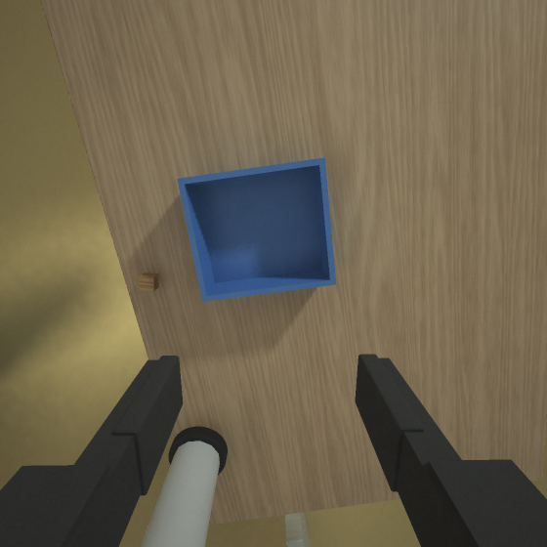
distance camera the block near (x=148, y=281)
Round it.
42 cm
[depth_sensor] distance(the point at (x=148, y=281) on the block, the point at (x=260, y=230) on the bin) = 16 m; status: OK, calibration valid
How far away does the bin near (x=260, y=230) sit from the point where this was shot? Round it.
42 cm
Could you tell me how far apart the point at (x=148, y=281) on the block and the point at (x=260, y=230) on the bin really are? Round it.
I think there's been a mix-up: it looks like 16 cm, not 16 m.
